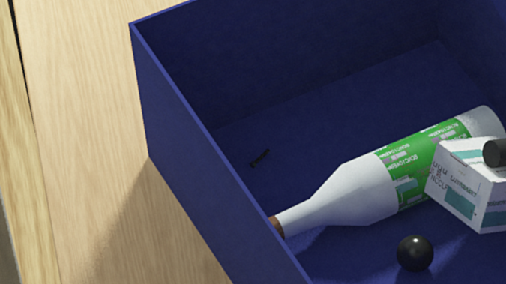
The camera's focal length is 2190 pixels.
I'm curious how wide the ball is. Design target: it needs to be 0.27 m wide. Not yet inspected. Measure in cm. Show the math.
Distance from the camera ~ 246.4 cm
Opposite edges: (401, 266), (427, 240)
Apparent size = sqrt((427 - 401)**2 + (266 - 240)**2) = 37 px
Real size = distance from the camera * apparent size / focal length = 246.4 * 37 / 2190 = 4.2 cm
